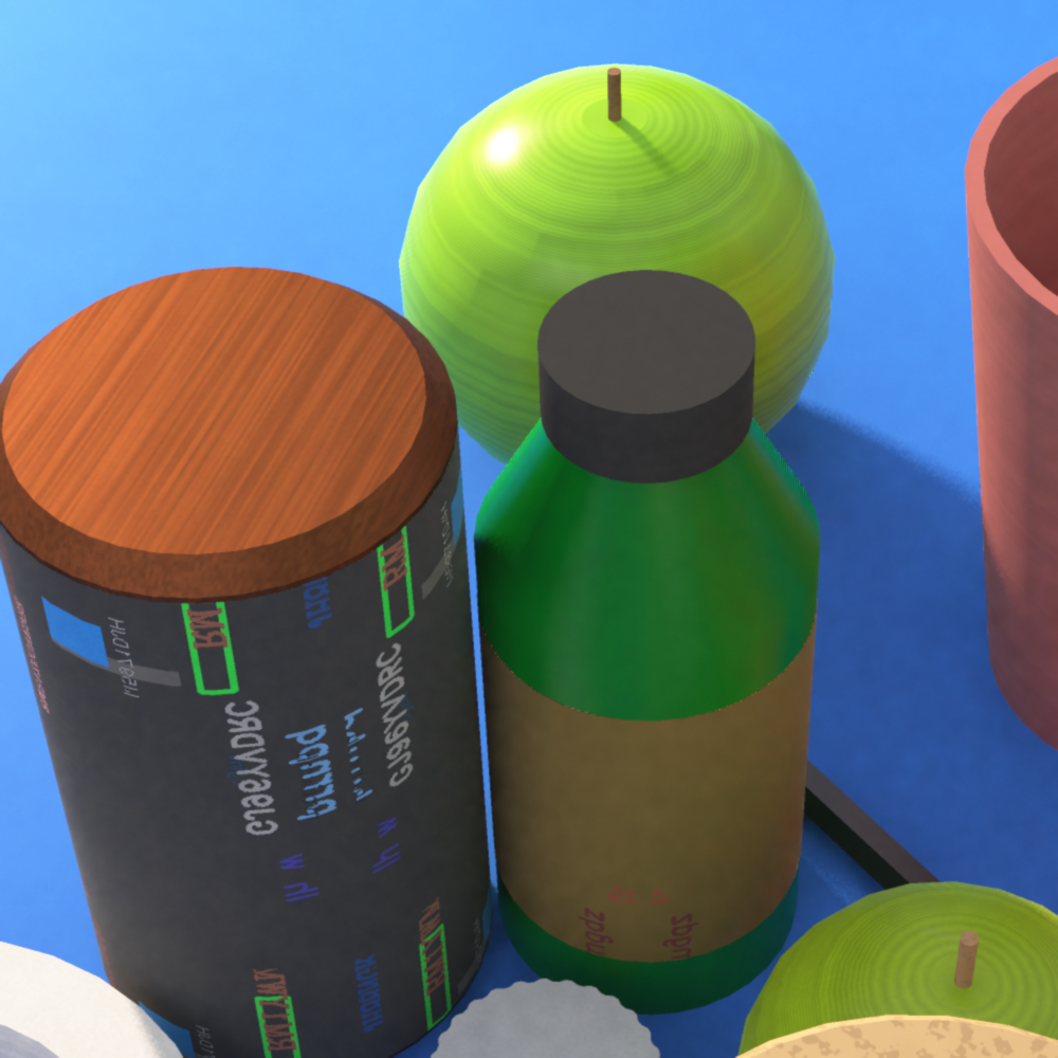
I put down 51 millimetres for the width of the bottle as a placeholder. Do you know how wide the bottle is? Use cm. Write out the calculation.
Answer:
Depth ≈ 39.2 cm
Opposite edges: (480, 642), (814, 642)
Span in the image = 814 - 480 = 334 px
Focal length ≈ 2630 px
True span = depth * span in the image / focal length = 39.2 * 334 / 2630 = 5.0 cm
